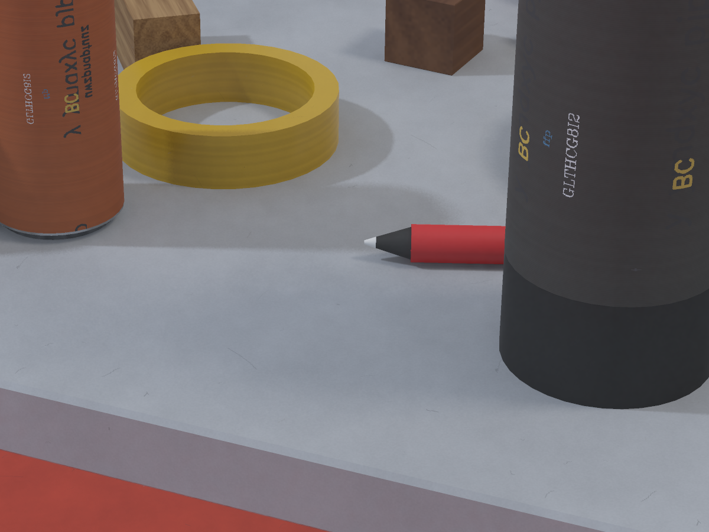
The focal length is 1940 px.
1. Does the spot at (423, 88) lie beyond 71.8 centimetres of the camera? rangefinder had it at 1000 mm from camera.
yes
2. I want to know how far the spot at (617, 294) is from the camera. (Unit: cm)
71.7 centimetres
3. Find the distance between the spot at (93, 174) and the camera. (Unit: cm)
84.1 centimetres
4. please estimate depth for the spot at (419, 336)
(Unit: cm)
78.6 centimetres
